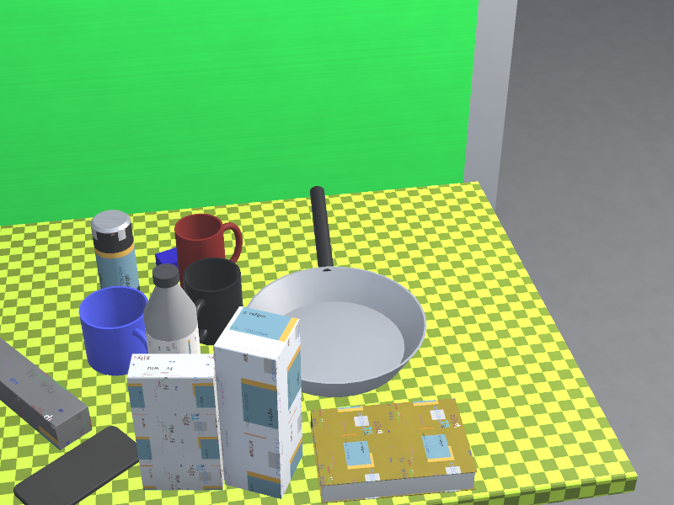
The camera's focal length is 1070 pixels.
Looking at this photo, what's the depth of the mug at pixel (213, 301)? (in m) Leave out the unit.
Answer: 1.372
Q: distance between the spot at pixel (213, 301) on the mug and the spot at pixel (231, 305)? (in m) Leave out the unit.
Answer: 0.028
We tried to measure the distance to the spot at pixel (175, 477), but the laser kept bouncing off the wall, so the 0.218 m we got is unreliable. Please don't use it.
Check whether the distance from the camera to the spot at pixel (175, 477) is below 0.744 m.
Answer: No
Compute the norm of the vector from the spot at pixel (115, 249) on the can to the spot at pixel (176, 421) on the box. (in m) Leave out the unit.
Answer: 0.35
